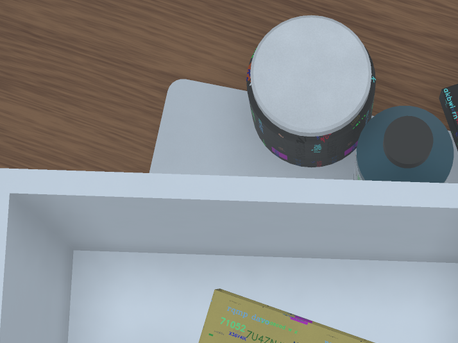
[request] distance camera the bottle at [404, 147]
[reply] roughly 0.93 m
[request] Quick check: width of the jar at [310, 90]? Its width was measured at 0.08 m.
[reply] 0.08 m
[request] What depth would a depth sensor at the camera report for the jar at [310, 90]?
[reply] roughly 0.95 m
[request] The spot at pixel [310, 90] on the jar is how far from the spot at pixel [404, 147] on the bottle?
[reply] roughly 0.07 m
